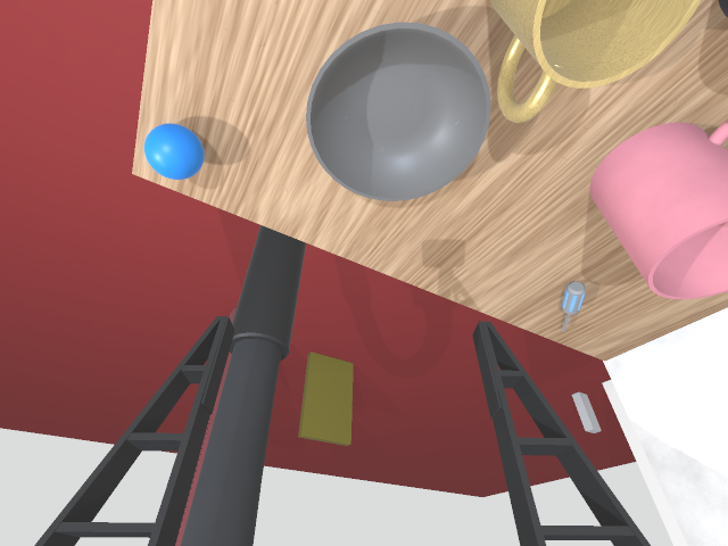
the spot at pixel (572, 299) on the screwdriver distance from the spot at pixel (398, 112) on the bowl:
0.312 m.
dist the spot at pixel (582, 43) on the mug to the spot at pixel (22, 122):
1.517 m.
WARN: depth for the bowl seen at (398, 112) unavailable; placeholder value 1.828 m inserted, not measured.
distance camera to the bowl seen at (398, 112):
0.285 m.
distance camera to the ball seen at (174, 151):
0.275 m.
